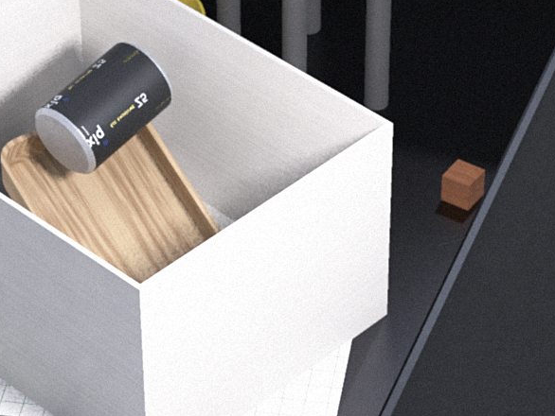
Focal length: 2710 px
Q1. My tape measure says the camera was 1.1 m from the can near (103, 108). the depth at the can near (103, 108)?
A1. Based on your figure, 1.1 m.

